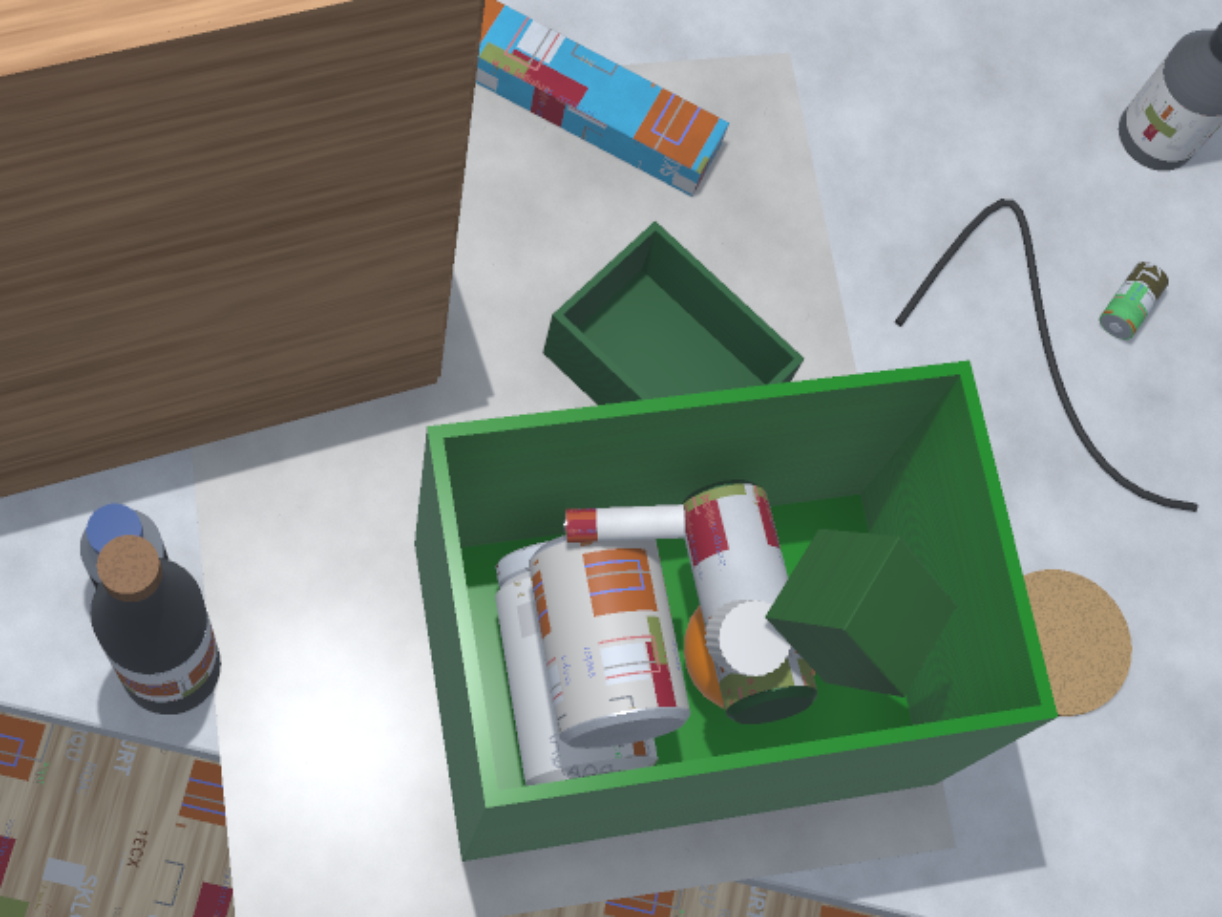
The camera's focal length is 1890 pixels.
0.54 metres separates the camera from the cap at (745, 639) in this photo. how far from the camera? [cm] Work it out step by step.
Depth ≈ 54.0 cm (as stated)
So the depth is 54.0 cm.
